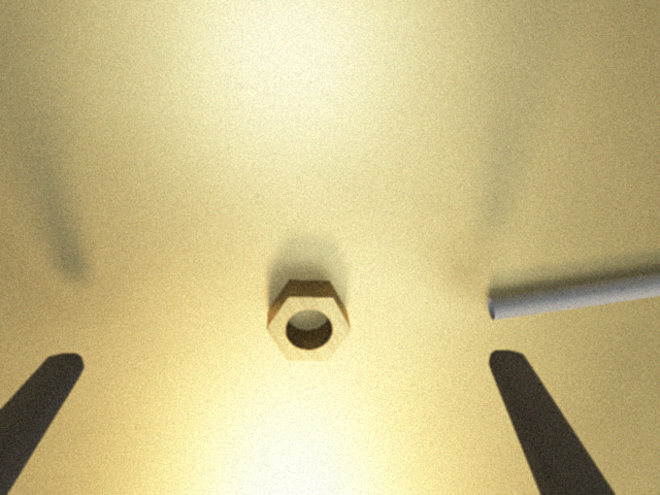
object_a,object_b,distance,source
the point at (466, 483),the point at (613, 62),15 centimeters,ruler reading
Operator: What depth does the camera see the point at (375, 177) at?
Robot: ~15.5 centimeters
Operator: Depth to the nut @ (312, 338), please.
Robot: ~16.8 centimeters
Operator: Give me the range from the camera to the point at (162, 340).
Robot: ~17.1 centimeters
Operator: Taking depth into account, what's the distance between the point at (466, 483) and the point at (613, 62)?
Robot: 15 centimeters
